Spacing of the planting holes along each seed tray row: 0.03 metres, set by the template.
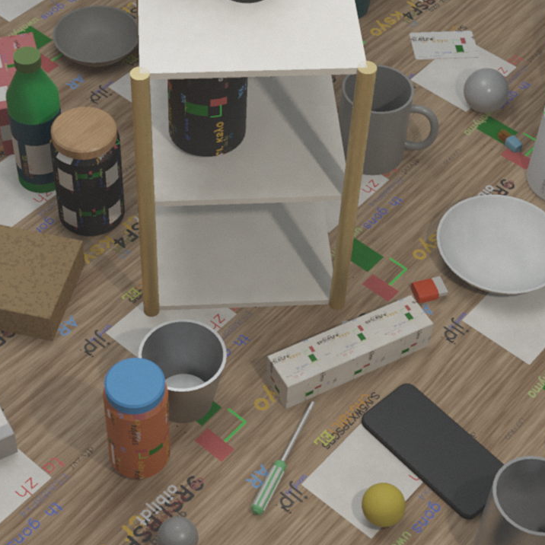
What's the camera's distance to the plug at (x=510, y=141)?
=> 1.6 metres
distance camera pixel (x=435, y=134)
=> 1.54 metres
